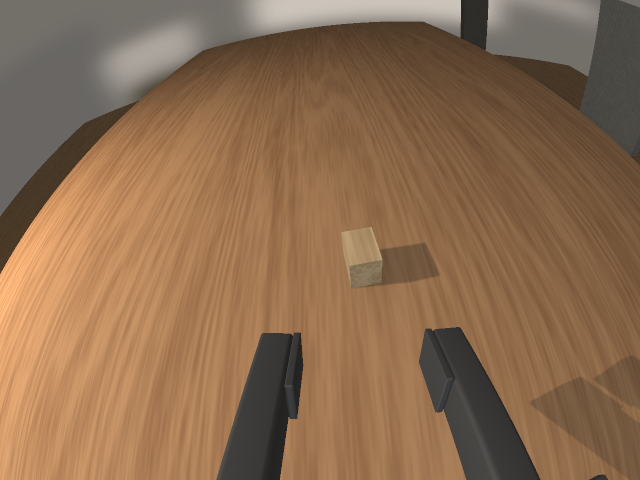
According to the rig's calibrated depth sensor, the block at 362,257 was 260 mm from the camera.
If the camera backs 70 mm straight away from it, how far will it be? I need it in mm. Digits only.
330
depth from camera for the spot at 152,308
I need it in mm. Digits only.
291
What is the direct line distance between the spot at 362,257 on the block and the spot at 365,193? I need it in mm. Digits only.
133
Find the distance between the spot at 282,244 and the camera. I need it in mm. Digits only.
330
